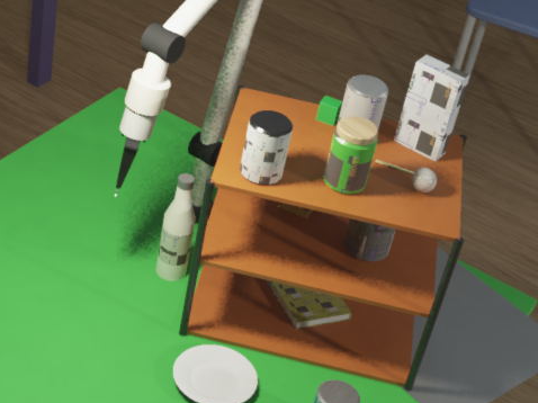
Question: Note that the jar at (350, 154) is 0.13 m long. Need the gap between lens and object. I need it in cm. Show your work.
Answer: Actual span = 13.0 cm (your figure)
Edges: (341, 193), (360, 117)
Apparent span = √((360 − 341)² + (193 − 117)²) = 78 px
Focal length ≈ 1220 px
Distance from the camera = focal length × actual span ÷ apparent span = 1220 × 13.0 ÷ 78 = 203.3 cm
